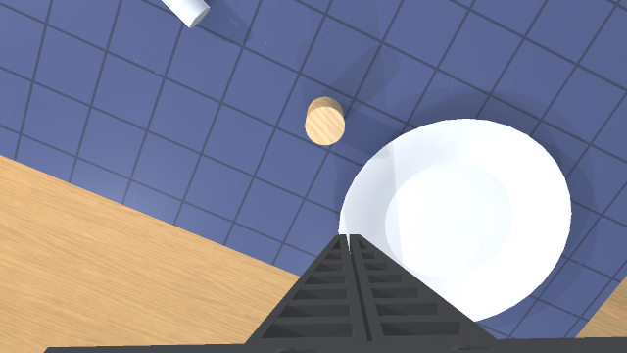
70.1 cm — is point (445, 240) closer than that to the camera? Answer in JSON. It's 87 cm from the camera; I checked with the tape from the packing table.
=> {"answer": false}
